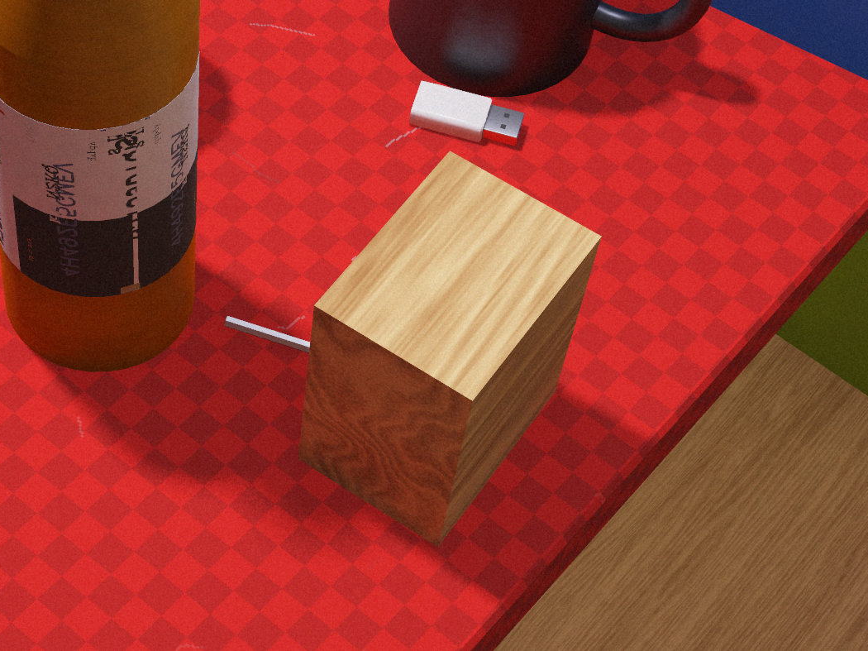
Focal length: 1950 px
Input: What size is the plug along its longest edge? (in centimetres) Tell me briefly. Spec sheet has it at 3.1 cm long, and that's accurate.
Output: Along its longest axis, the plug measures 3.1 cm.
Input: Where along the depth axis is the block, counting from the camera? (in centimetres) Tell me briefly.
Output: Seen from the camera, the block lies at a depth of 43.2 cm.
